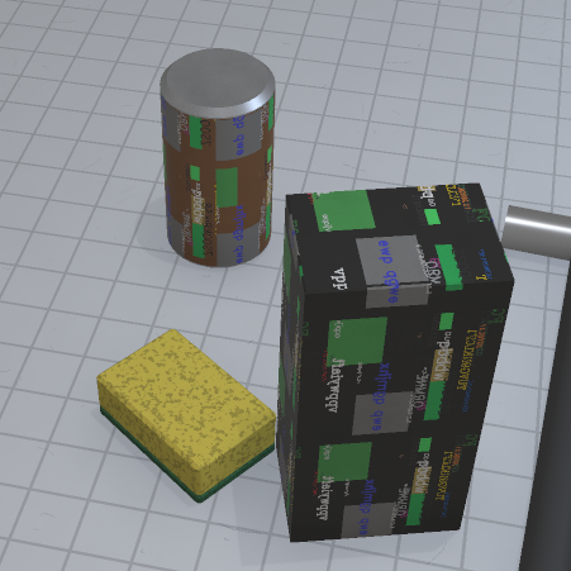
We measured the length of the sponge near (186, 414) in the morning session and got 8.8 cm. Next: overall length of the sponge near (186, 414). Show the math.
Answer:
Physical size = 8.8 cm, as given
So the length is 8.8 cm.
